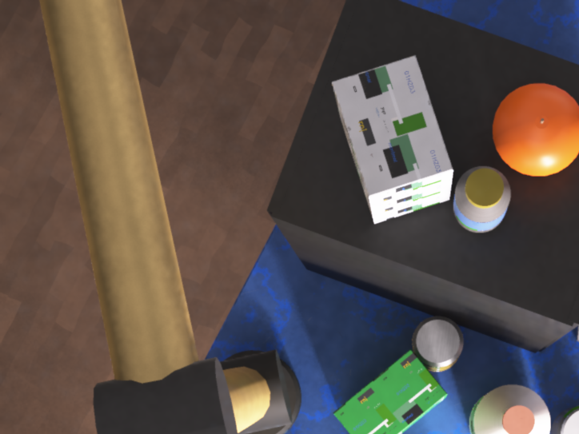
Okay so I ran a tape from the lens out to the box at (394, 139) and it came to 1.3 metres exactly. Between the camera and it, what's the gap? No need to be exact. 1.3 metres
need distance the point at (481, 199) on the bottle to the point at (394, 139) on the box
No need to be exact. ~0.1 metres
